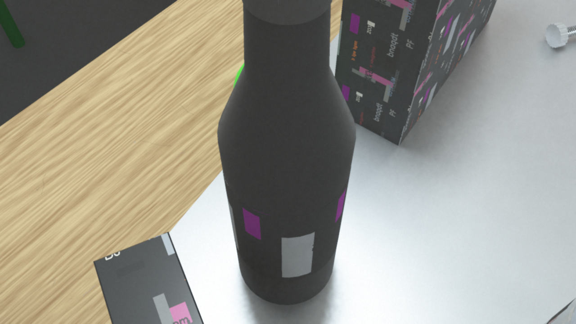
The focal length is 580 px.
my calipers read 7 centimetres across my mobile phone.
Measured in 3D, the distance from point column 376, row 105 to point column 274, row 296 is 15 centimetres.
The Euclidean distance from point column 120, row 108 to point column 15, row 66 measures 96 centimetres.
